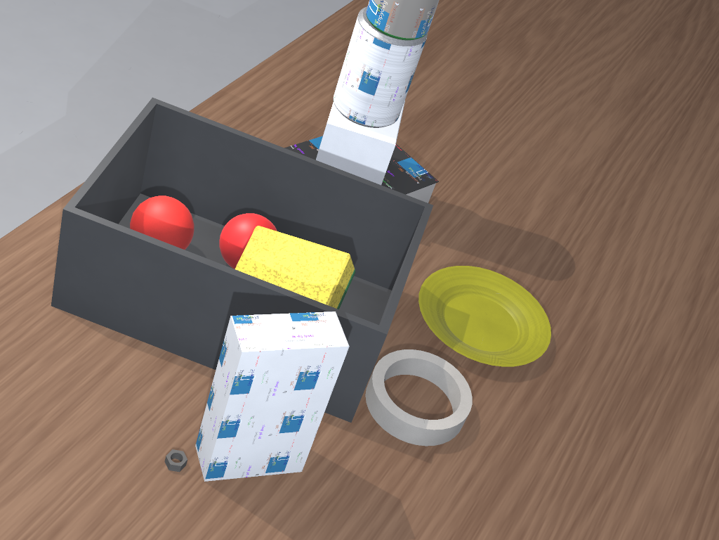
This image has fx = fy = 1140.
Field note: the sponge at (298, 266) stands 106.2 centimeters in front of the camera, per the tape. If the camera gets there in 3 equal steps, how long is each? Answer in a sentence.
Going by the figure you gave, it's 35.4 centimeters.
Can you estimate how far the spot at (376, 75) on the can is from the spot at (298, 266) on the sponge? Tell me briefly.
22.9 centimeters
